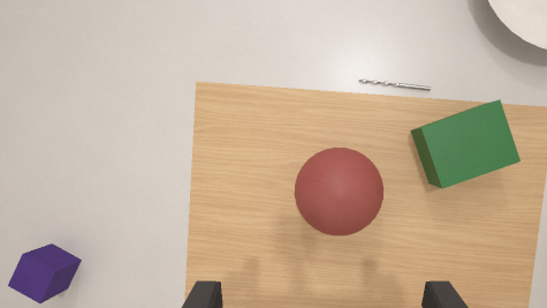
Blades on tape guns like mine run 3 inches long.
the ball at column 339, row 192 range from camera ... 9.1 inches.
